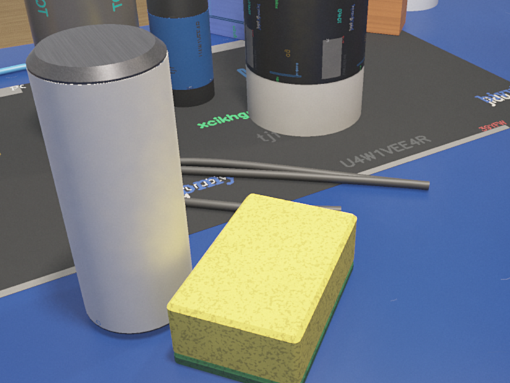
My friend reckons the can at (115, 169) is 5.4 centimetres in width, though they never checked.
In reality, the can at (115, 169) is 5.1 centimetres wide.
